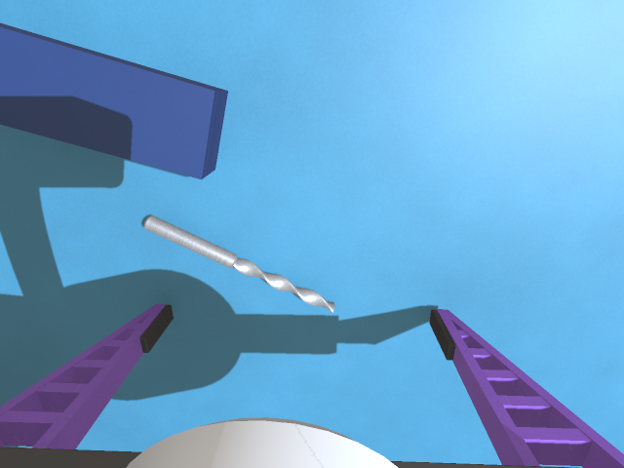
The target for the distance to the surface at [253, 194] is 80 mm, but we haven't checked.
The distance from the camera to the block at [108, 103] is 96 mm.
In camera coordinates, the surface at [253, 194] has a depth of 121 mm.
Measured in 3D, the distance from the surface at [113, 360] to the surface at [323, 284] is 76 mm.
